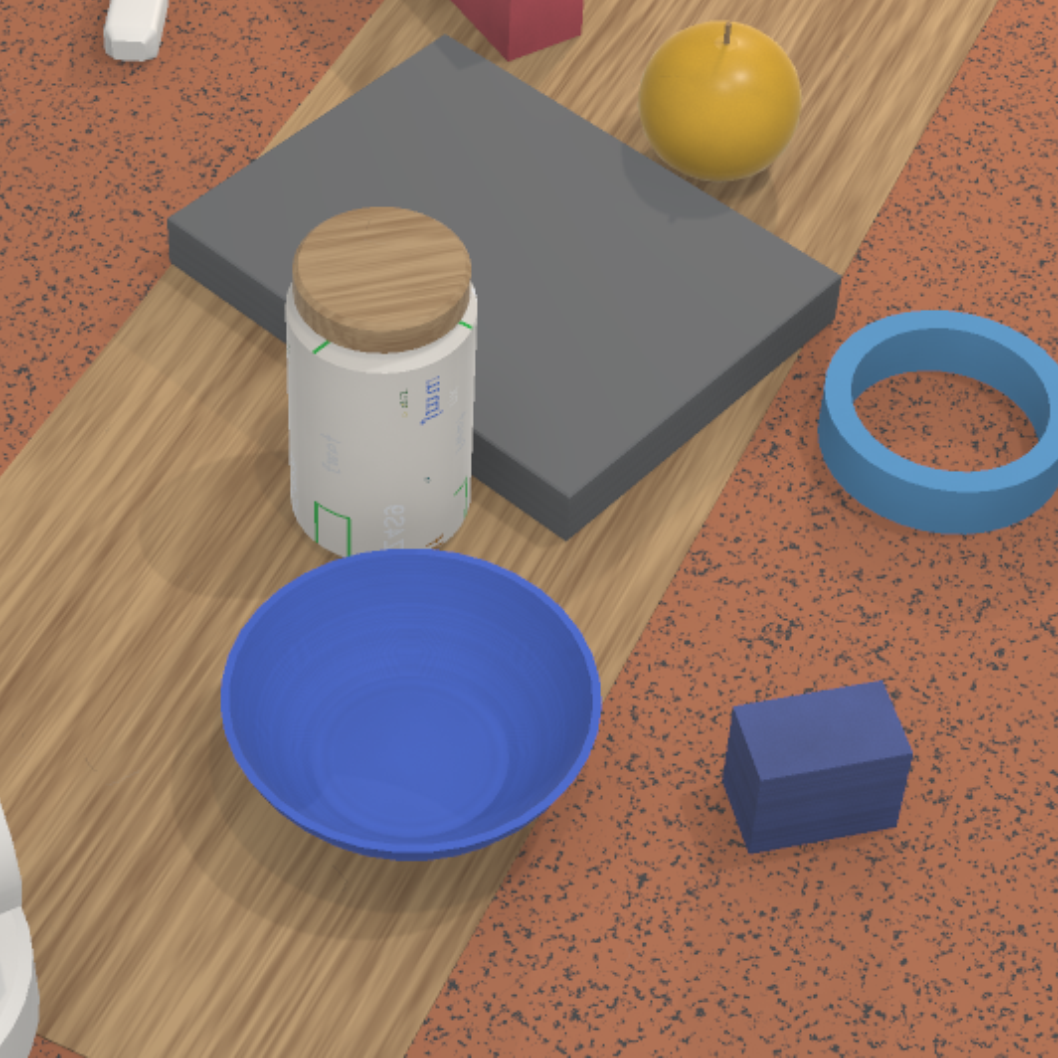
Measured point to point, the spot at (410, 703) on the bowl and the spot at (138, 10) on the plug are 15.4 inches apart.
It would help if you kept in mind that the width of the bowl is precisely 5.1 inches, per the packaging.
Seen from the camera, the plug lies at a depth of 49.9 inches.
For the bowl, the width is 5.1 inches.
